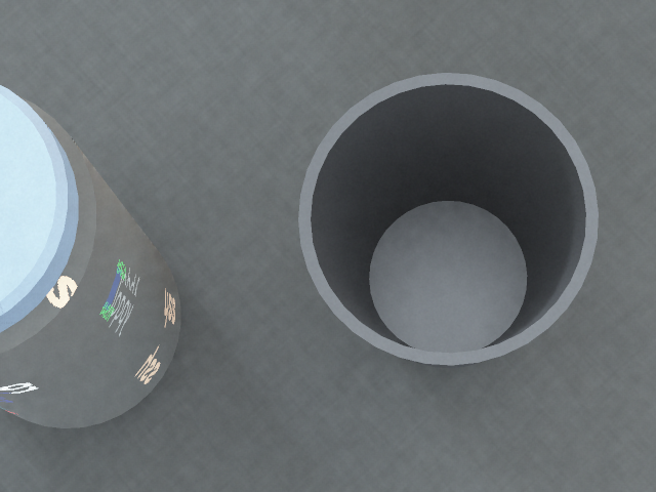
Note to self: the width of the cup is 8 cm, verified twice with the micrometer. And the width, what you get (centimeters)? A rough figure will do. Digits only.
8
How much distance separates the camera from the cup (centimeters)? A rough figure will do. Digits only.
57
